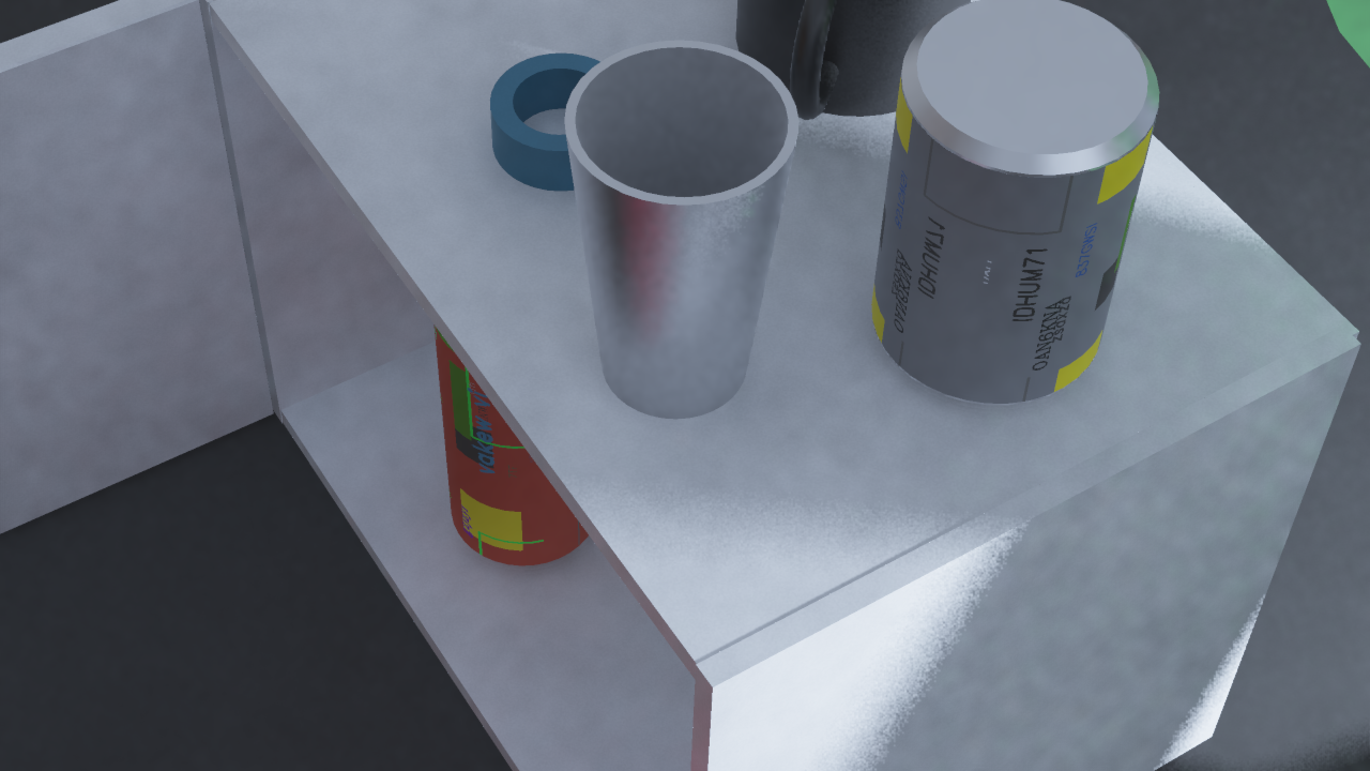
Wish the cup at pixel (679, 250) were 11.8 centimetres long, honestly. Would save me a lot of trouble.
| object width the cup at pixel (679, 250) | 5.8 centimetres. |
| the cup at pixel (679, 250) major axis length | 11.6 centimetres. |
